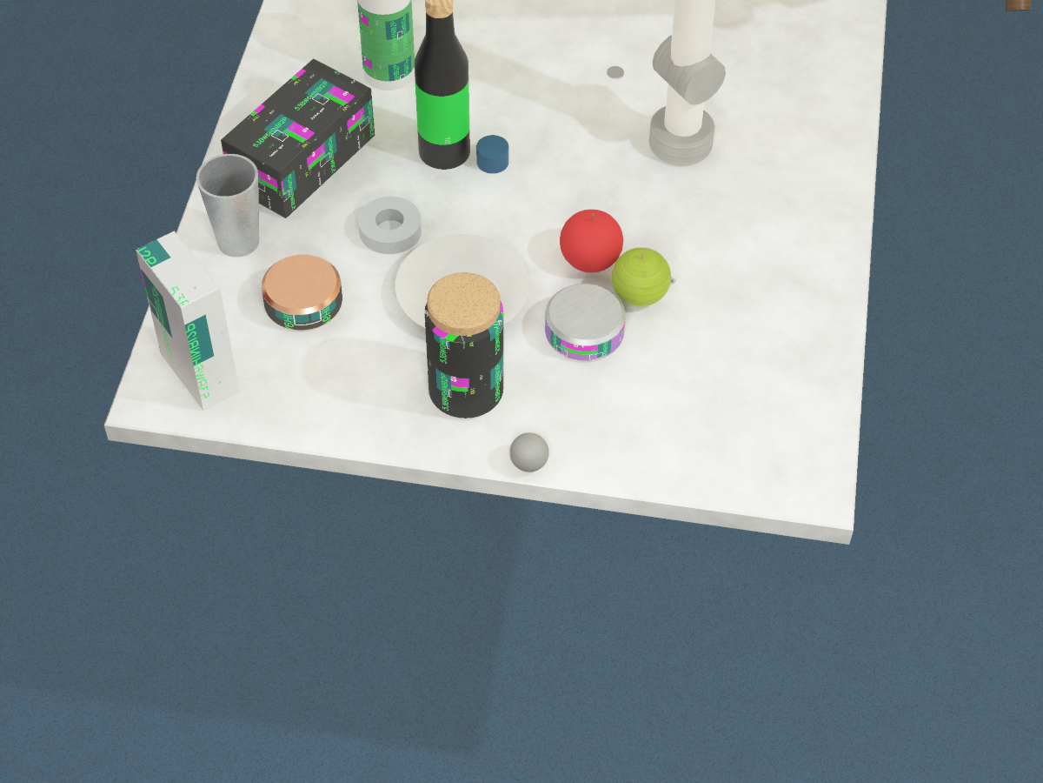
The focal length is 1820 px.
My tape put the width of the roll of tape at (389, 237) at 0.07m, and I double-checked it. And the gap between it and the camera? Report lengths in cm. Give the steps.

Actual span = 7.0 cm (given)
Opposite edges: (358, 225), (421, 225)
Span in pixels = 421 - 358 = 63 px
Depth = focal length · actual span / span in pixels = 1820 · 7.0 / 63 = 202.2 cm
